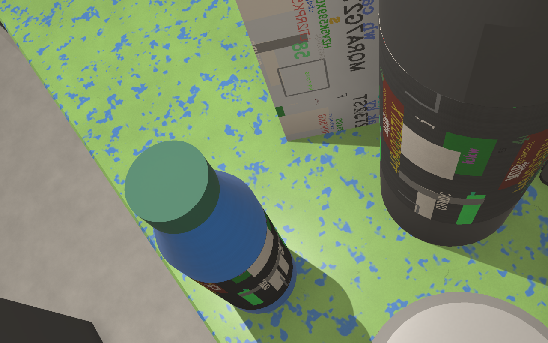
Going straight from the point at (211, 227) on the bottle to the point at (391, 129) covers 8 cm.
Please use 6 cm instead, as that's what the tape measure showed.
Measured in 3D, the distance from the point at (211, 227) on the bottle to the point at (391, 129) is 6 cm.
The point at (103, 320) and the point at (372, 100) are 70 cm apart.
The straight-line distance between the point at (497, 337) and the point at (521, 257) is 10 cm.
